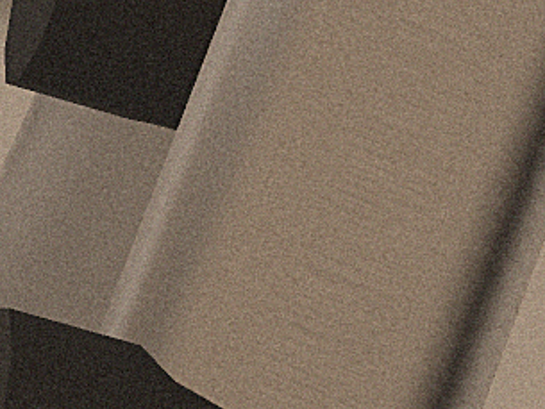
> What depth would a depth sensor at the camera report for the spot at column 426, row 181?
103.3 cm
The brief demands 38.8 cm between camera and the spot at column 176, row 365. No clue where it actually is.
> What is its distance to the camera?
102.6 cm
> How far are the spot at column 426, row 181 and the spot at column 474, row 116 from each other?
1.4 cm
